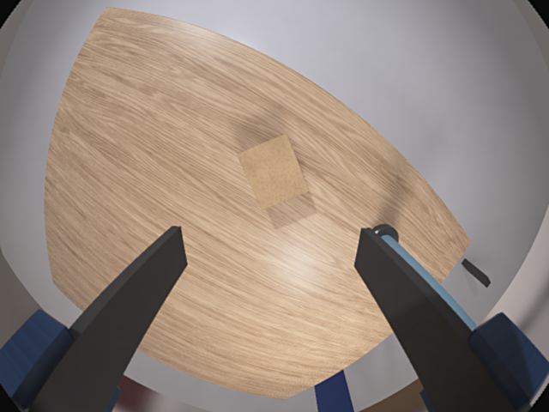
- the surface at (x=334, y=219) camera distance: 41.5 cm
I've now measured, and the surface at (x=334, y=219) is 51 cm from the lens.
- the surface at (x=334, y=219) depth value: 51 cm
